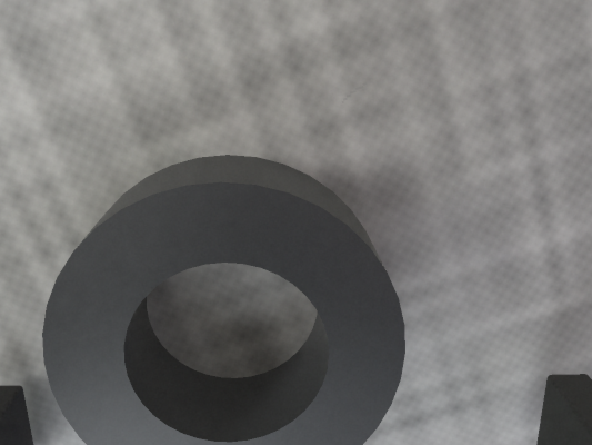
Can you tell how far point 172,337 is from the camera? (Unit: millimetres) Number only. 112
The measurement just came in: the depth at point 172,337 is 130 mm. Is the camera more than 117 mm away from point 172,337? yes
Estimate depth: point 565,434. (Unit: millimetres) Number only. 119
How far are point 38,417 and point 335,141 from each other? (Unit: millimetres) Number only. 91
